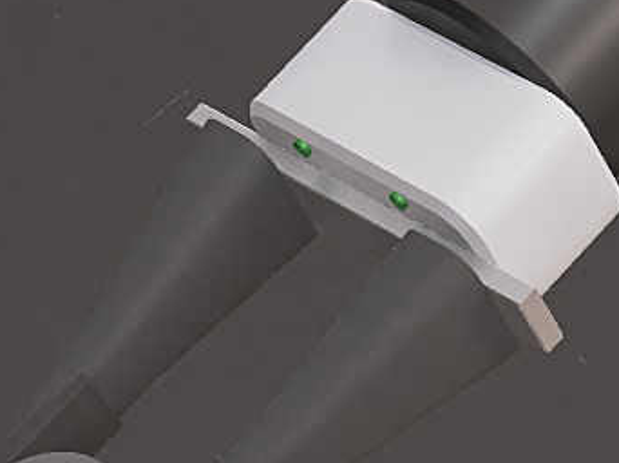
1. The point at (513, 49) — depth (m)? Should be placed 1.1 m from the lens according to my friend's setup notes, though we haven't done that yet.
about 1.32 m
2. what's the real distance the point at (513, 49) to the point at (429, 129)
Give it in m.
about 0.03 m
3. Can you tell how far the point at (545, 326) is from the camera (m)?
about 1.3 m
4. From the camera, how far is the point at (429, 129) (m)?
about 1.32 m
